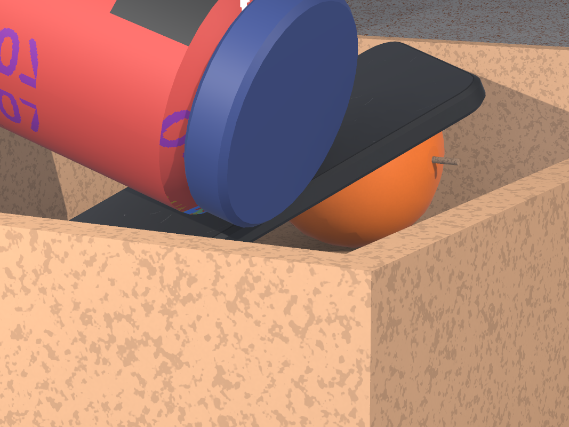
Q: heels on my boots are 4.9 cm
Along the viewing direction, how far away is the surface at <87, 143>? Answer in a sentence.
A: That's 54.1 cm.
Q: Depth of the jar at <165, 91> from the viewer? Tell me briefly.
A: Looks like 51.6 cm.
